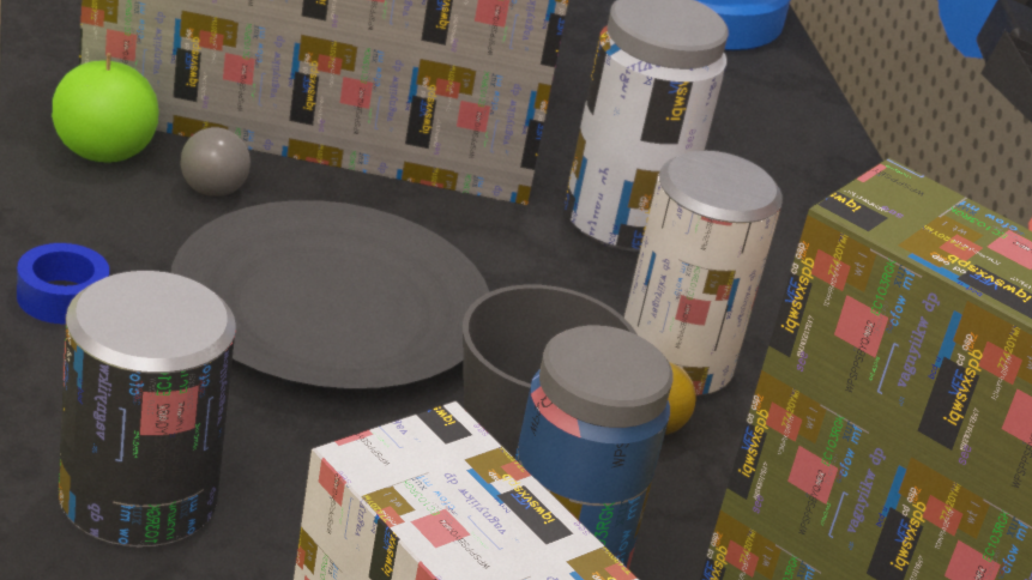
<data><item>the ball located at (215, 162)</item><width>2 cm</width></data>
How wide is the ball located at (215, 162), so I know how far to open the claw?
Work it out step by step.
Physical size = 2.0 cm (given)
So the width is 2.0 cm.
